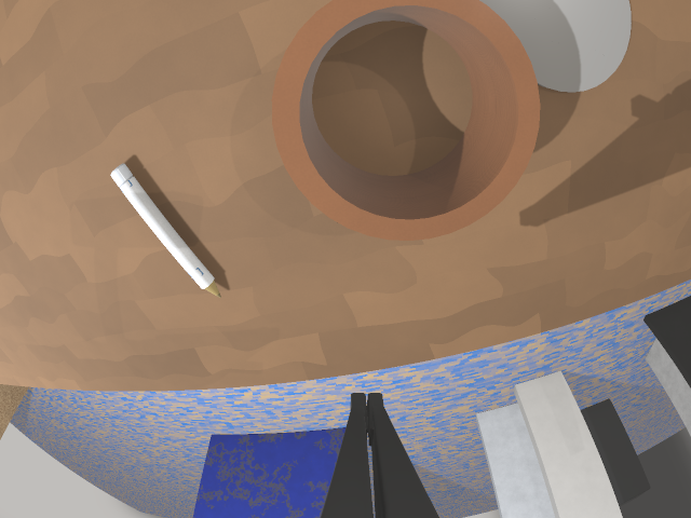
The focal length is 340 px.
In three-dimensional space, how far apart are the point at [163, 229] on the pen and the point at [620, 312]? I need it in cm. 164.7cm
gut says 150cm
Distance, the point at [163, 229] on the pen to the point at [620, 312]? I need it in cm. 164.7cm
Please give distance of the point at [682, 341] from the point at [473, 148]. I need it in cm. 174cm
